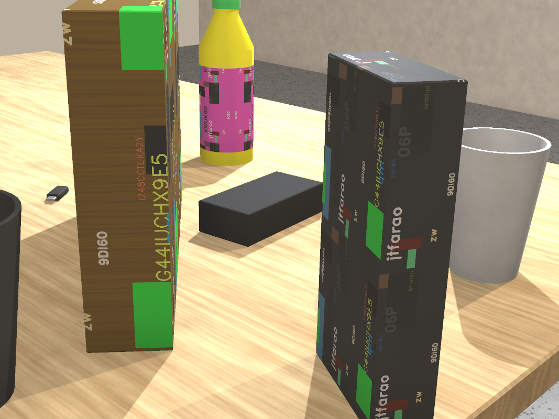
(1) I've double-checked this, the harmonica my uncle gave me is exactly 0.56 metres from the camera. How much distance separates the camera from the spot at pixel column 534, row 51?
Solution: Estimated at 4.108 metres.
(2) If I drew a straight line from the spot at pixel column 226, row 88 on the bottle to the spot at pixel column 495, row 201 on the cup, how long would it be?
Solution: Around 0.363 metres, point to point.
